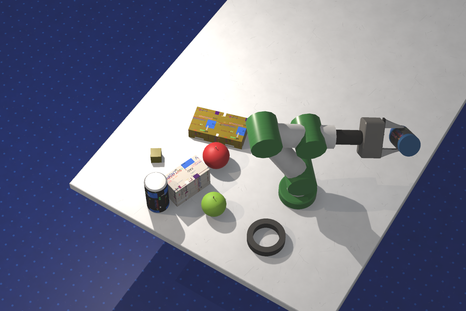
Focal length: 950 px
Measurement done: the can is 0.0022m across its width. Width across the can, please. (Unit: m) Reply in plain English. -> It looks closer to 0.06m, so I'd double-check that 0.0022m.
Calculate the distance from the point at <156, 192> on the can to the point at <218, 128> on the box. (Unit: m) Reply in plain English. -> approx 0.33m
